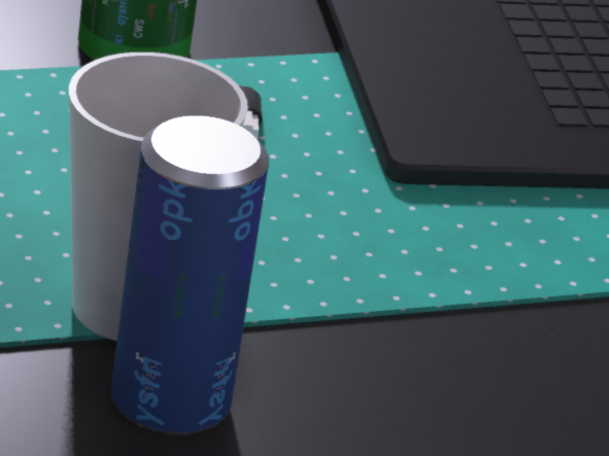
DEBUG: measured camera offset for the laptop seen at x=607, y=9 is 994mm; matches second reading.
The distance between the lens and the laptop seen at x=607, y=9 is 994mm.
